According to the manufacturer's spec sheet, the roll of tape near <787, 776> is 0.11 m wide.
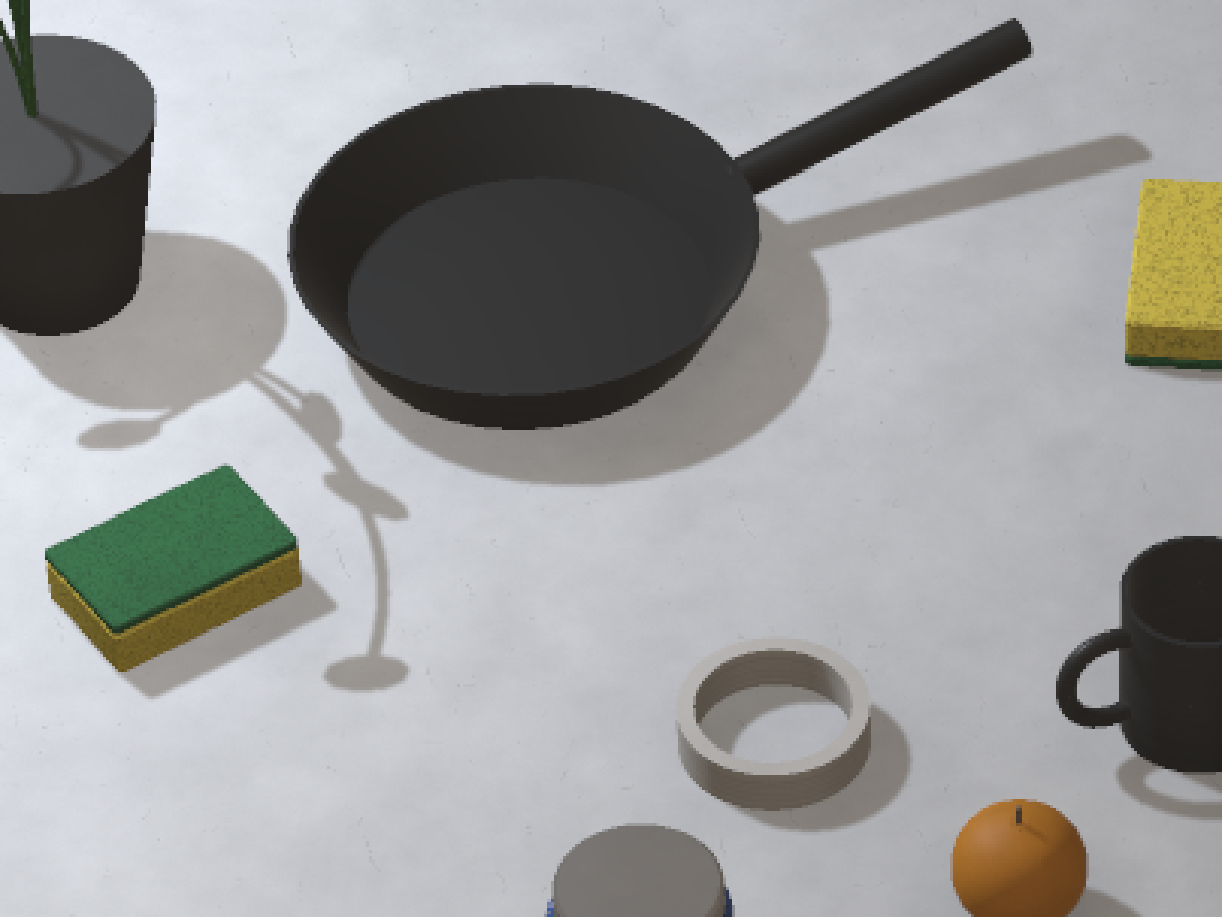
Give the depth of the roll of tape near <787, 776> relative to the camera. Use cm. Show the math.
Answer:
True size ≈ 11.0 cm (given)
Endpoints: (679, 723), (869, 723)
Apparent size = 869 − 679 = 190 px
Focal length ≈ 6840 px
Depth = focal length × true size / apparent size = 6840 × 11.0 / 190 = 396.0 cm
